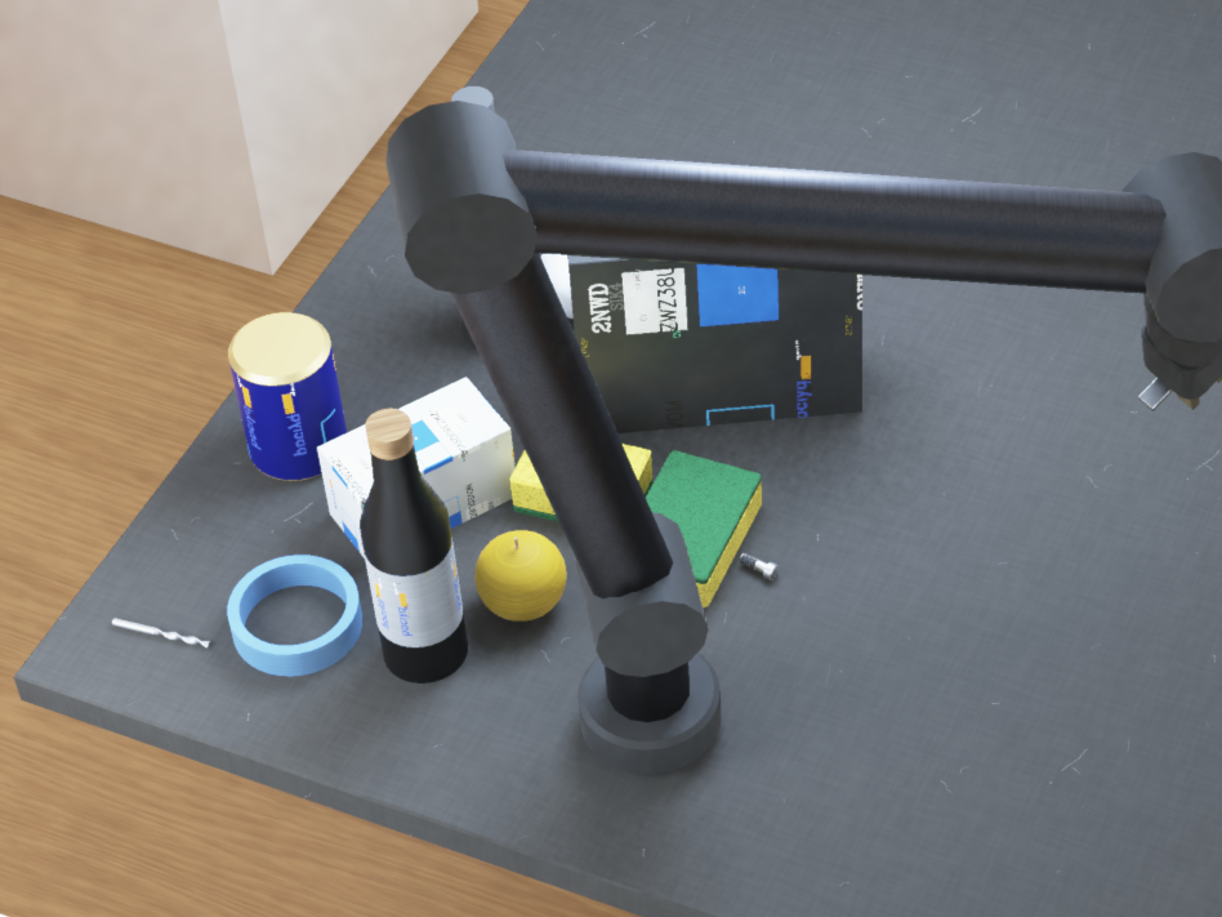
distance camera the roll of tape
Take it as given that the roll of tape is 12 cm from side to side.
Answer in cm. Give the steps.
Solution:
Physical span ≈ 12.0 cm (from the question)
Opposite edges: (231, 630), (359, 601)
Span in the image = √((359 − 231)² + (630 − 601)²) = 131 px
Focal length ≈ 2990 px
Depth = focal length × physical span ÷ span in the image = 2990 × 12.0 ÷ 131 = 273.9 cm
